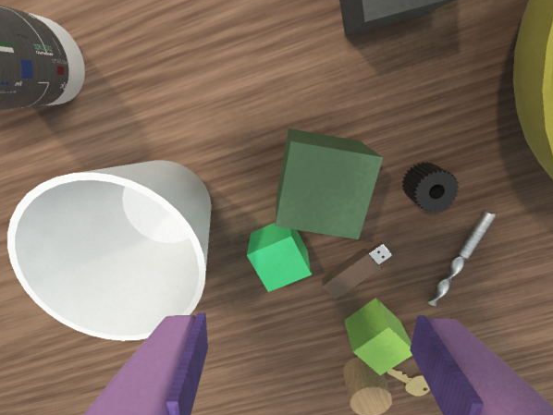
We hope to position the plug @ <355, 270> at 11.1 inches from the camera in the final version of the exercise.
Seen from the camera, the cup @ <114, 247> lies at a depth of 7.8 inches.
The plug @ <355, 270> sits 8.7 inches from the camera.
